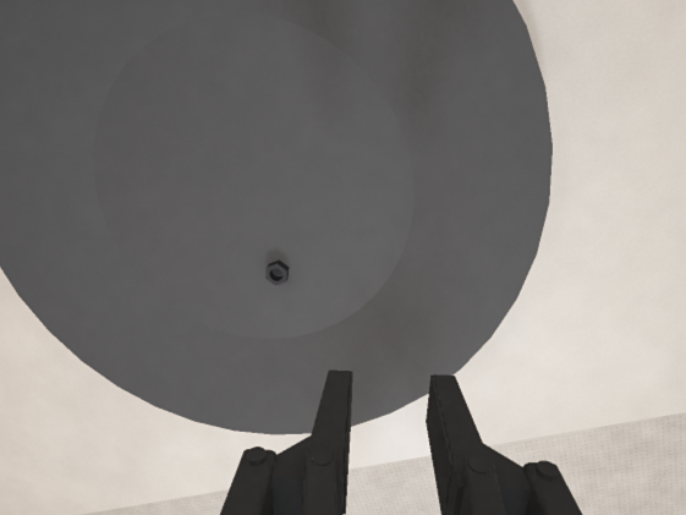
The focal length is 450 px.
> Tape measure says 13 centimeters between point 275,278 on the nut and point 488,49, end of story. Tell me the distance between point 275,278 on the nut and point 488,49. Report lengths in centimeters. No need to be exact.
13 centimeters
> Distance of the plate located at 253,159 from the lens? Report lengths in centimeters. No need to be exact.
20 centimeters
